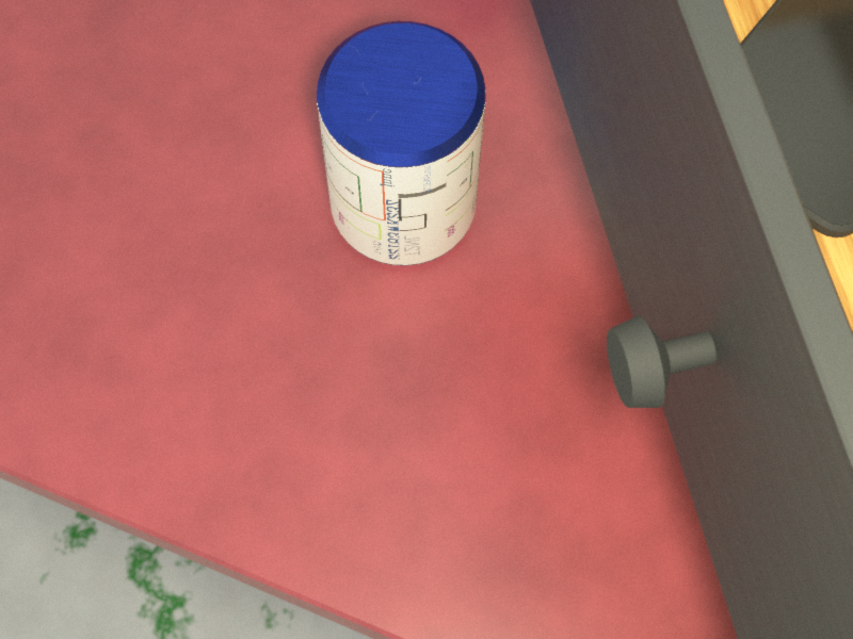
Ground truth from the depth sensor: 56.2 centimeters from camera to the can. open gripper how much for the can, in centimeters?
7 centimeters
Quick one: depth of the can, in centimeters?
56.2 centimeters
